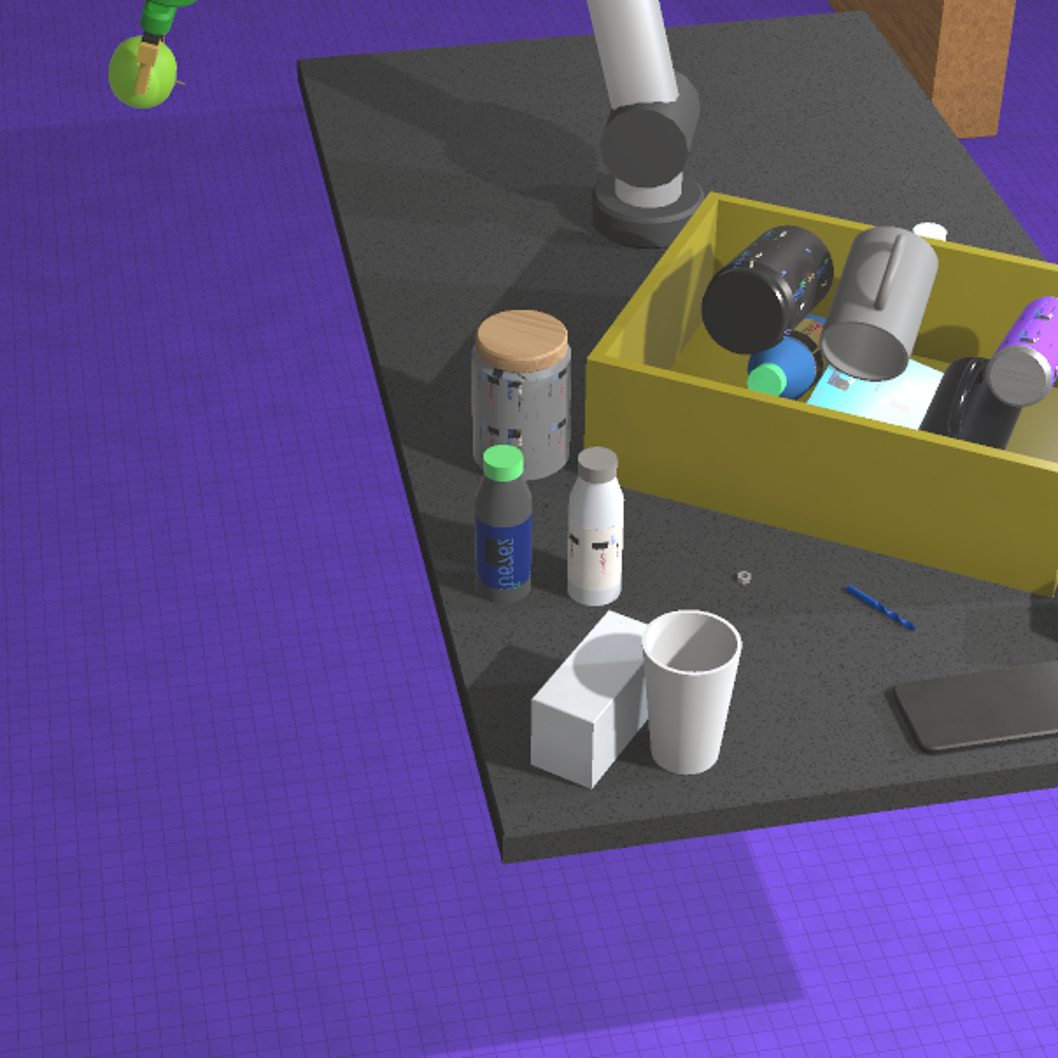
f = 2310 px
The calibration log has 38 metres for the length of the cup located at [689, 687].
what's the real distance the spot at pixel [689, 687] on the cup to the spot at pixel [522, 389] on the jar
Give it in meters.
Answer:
about 0.37 metres
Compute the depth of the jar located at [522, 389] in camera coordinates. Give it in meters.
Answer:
about 1.89 metres
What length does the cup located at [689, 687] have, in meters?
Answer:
I think there's been a mix-up: it looks like 0.12 metres, not 38 metres.
